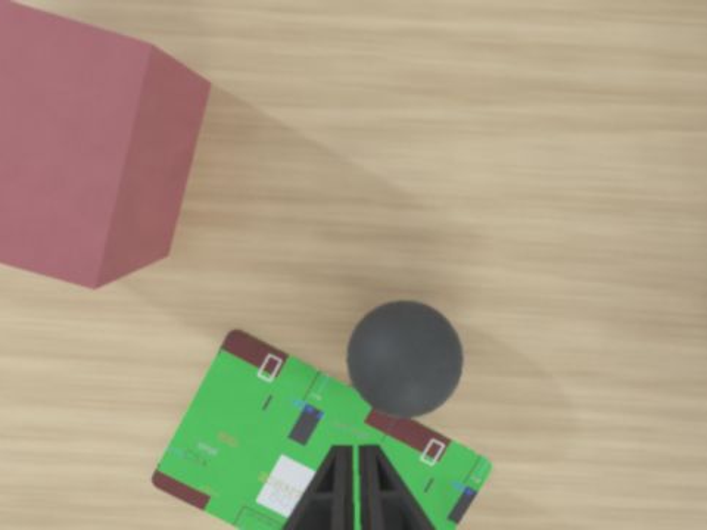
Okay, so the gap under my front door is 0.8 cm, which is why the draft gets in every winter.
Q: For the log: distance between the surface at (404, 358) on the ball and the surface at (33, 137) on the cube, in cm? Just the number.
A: 8.9
